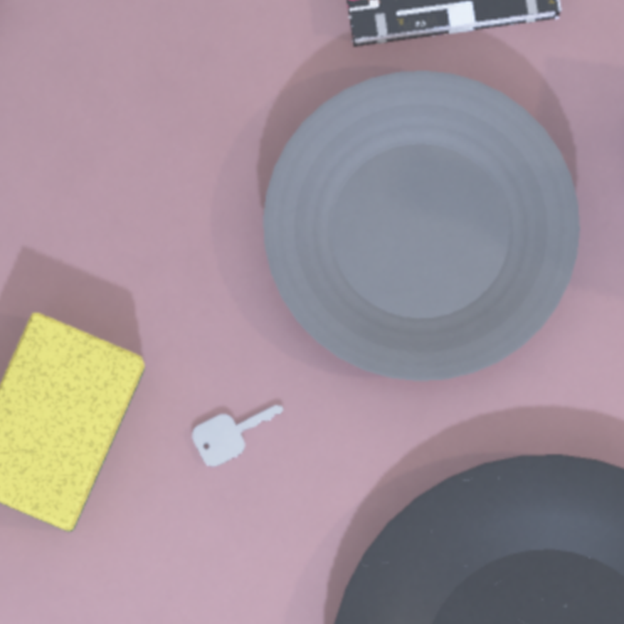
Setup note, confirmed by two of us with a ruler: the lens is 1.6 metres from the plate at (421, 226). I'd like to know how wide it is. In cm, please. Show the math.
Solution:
Distance from the camera ≈ 160.0 cm (from the question)
Edge pixels: (280, 155), (560, 295)
Apparent span = √((560 − 280)² + (295 − 155)²) = 313 px
Focal length ≈ 2780 px
Real span = distance from the camera × apparent span / focal length = 160.0 × 313 / 2780 = 18.0 cm
